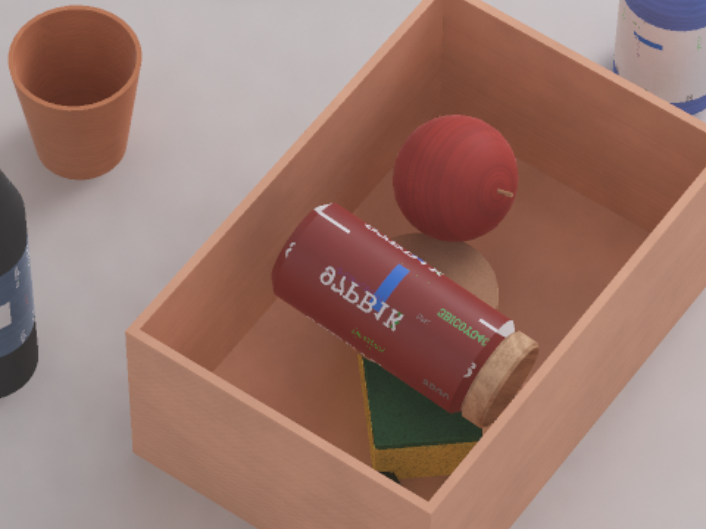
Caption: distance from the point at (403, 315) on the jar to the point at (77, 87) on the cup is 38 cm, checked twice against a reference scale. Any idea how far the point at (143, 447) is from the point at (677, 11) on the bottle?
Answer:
It comes to 49 cm.
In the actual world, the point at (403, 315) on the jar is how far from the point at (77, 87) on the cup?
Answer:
38 cm
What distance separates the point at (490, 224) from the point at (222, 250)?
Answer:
I get 19 cm.
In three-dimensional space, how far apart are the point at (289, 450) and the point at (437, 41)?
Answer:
It comes to 38 cm.
